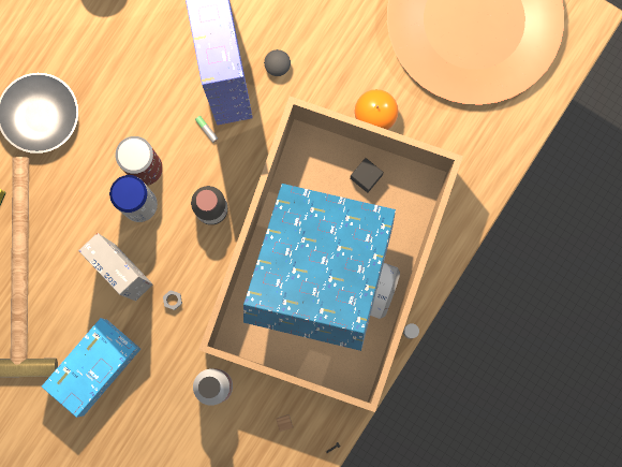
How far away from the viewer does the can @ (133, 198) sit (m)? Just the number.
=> 1.9
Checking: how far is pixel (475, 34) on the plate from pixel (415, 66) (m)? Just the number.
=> 0.11
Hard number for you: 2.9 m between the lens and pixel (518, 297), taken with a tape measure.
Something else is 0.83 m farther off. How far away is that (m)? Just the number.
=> 3.73
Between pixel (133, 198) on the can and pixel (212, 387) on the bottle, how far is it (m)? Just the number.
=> 0.29
